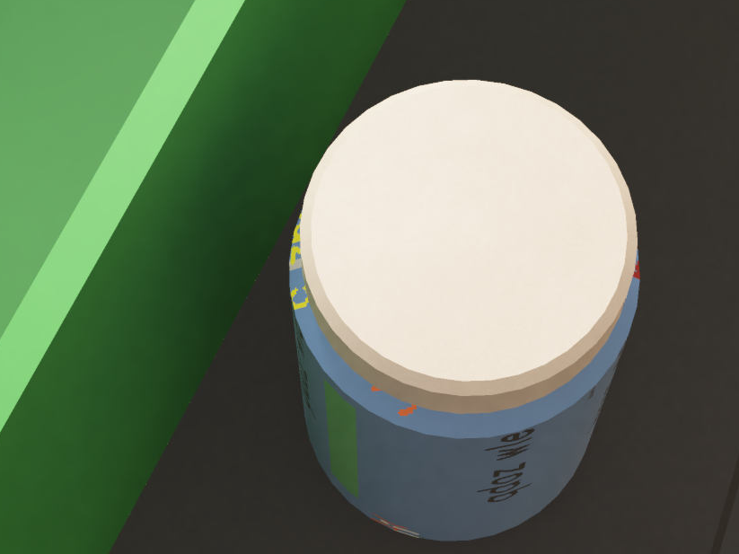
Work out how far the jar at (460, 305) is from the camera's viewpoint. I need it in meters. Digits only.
0.356

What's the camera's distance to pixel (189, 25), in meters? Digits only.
0.363

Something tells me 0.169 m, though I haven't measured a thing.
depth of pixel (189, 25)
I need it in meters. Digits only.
0.363

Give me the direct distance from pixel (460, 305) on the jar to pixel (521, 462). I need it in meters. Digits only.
0.05

